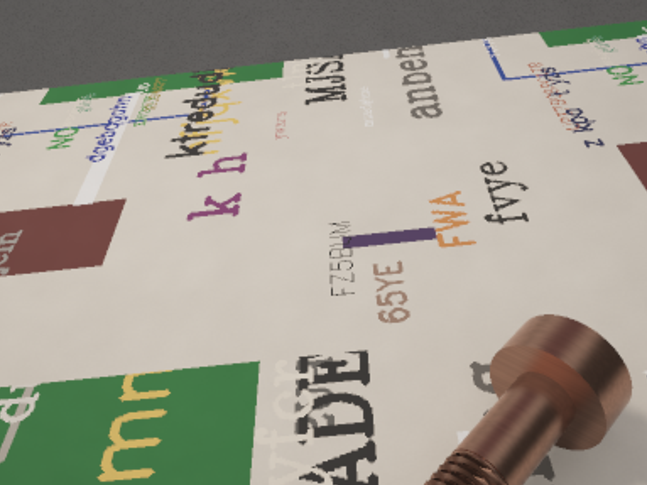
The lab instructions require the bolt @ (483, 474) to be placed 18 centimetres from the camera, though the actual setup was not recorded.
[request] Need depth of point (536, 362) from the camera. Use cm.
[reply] 16.4
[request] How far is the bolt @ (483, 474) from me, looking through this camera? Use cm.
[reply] 14.8
